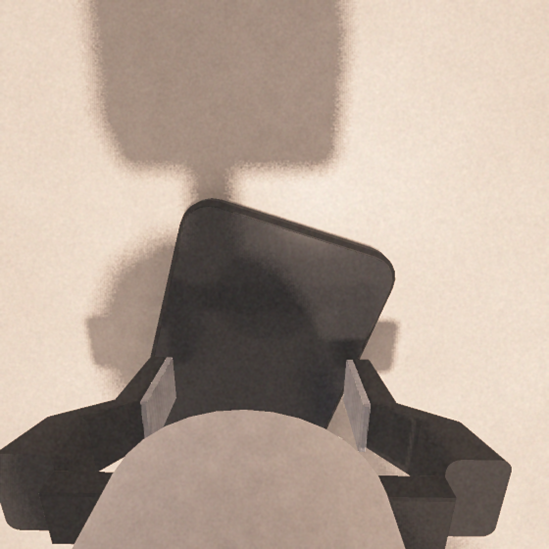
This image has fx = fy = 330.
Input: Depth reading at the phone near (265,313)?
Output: 12.1 centimetres
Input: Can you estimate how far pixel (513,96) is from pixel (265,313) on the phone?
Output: 10.6 centimetres
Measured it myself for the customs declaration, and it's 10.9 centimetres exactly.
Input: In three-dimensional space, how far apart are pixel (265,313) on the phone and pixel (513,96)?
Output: 10.9 centimetres
